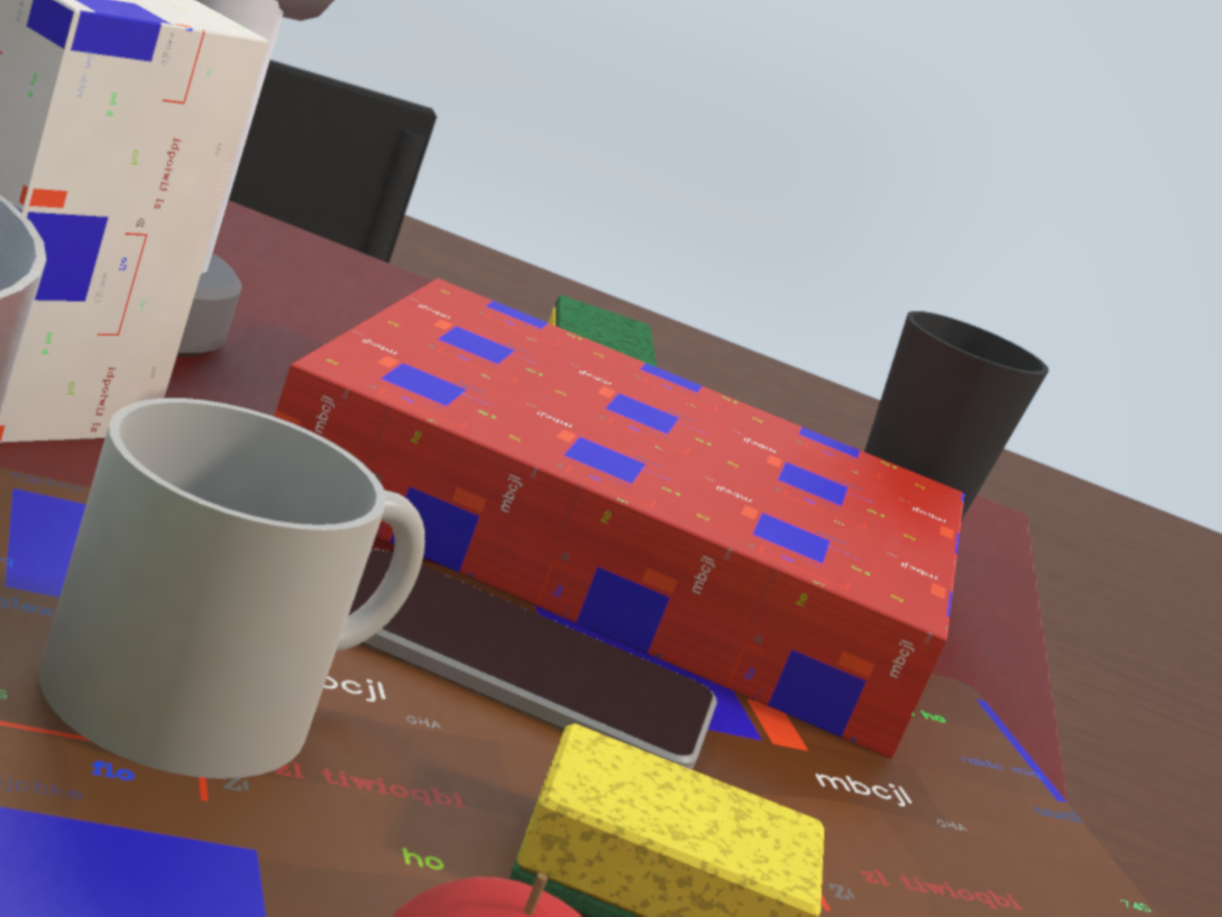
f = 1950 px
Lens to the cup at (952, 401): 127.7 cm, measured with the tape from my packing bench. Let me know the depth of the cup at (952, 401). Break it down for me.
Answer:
Distance ≈ 127.7 cm (your figure)
There's nothing to calculate: the depth is 127.7 cm.
